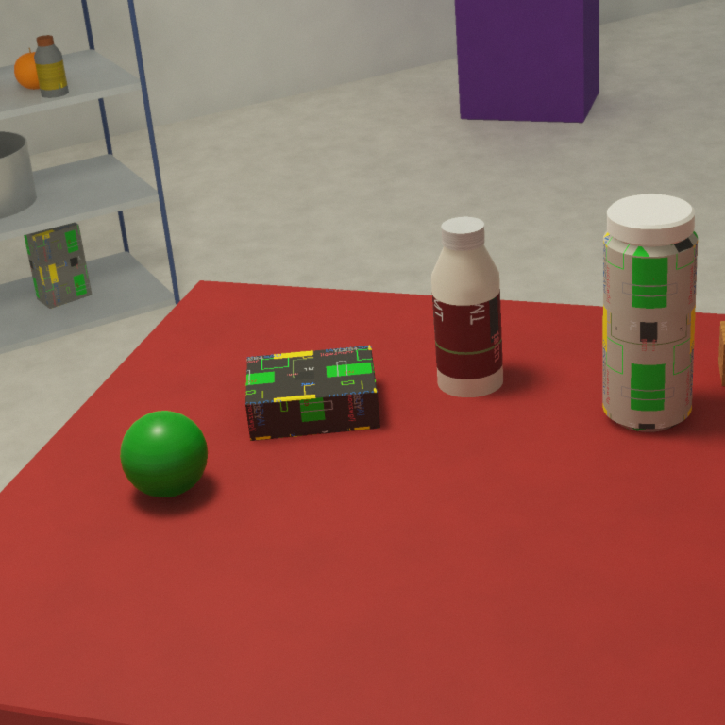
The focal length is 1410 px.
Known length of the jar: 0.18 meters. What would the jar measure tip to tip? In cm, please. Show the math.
Actual size ~ 18.0 cm (your figure)
Answer: 18.0 cm
